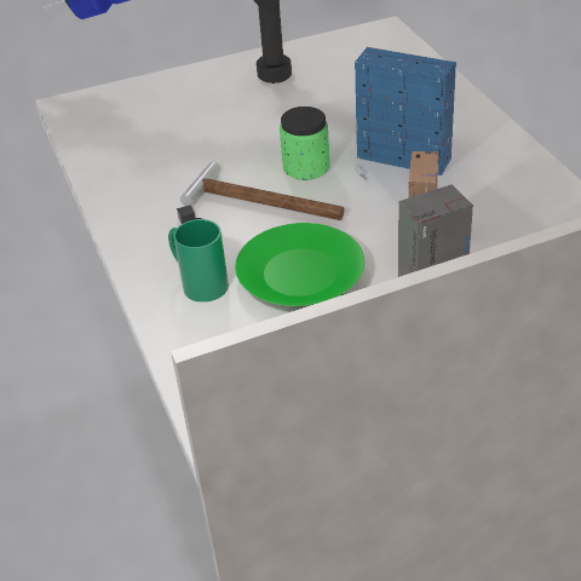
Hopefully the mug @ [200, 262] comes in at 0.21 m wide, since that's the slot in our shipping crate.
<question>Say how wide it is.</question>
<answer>0.07 m</answer>
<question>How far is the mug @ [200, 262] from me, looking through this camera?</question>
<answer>1.5 m</answer>
